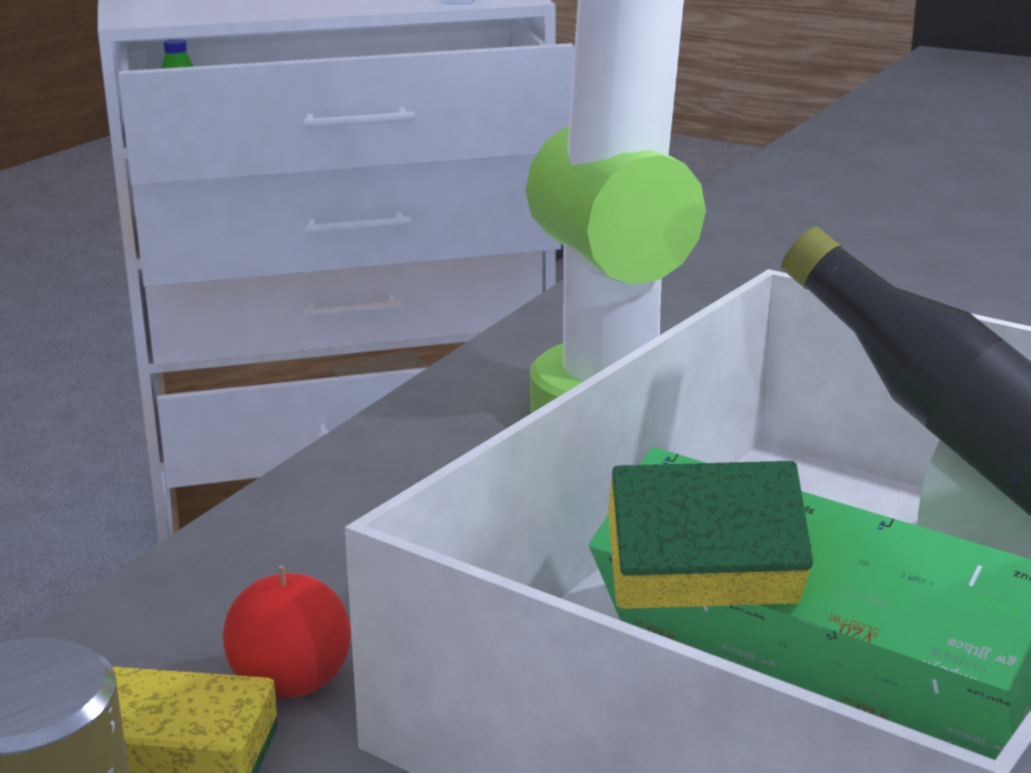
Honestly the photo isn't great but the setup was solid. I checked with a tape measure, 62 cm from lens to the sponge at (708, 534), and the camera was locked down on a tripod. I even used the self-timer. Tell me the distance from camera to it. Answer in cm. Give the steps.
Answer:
Distance from the camera = 62.0 cm (your figure)
So the depth is 62.0 cm.
